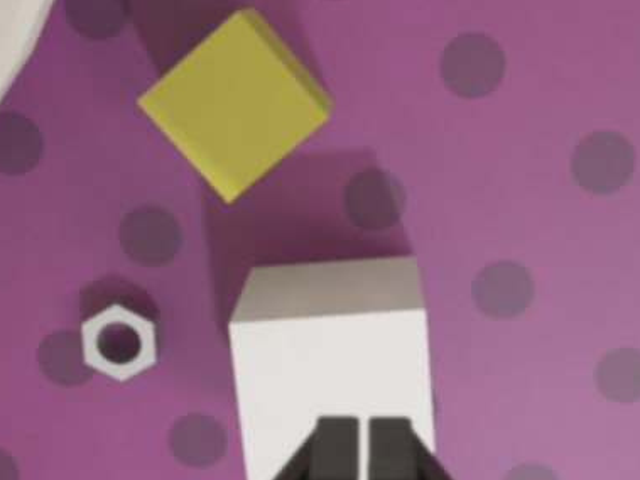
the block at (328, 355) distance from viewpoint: 189 mm
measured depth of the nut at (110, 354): 227 mm
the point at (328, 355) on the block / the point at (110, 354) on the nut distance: 63 mm
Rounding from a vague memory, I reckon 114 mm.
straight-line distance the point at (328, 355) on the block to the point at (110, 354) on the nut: 63 mm
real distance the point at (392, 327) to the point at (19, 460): 110 mm
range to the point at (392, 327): 187 mm
